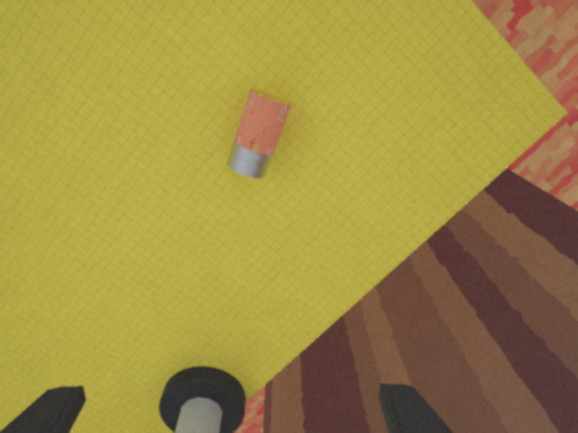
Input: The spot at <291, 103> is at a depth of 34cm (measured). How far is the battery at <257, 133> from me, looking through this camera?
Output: 32cm
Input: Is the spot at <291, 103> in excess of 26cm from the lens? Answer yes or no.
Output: Yes
